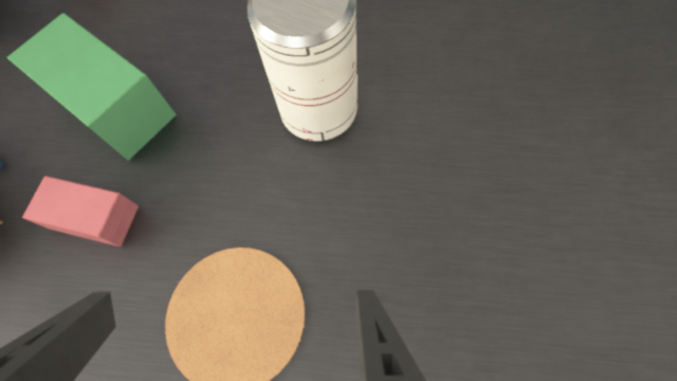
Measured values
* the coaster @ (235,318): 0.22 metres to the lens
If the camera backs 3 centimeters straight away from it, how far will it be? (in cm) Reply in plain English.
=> That comes to 25 centimeters.
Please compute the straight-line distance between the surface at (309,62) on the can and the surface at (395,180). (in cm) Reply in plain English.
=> From the surface at (309,62) on the can to the surface at (395,180) it is 9.1 centimeters.
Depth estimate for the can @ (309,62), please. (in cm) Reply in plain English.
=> The depth at the can @ (309,62) is 18.8 centimeters.
